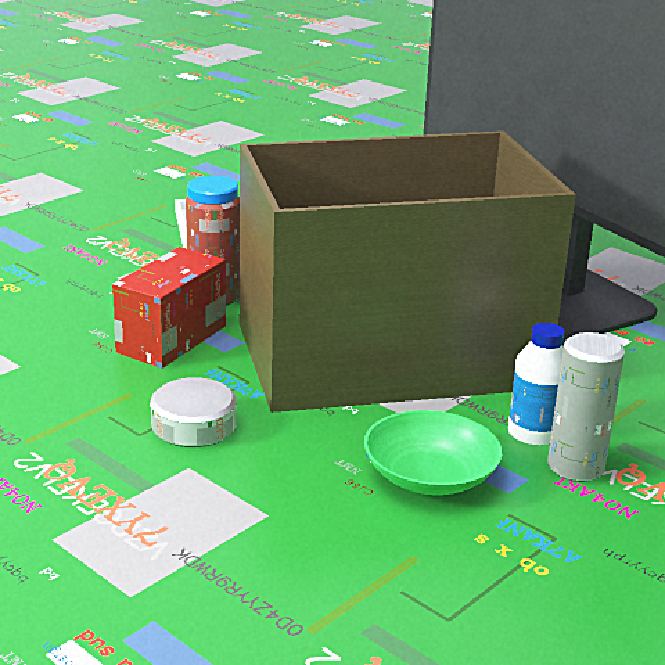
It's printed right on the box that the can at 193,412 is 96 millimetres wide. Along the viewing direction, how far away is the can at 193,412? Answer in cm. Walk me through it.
True size = 9.6 cm (from the question)
Endpoints: (151, 412), (236, 412)
Size in the image = 236 − 151 = 85 px
Focal length ≈ 1210 px
Depth = focal length × true size ÷ size in the image = 1210 × 9.6 ÷ 85 = 136.7 cm
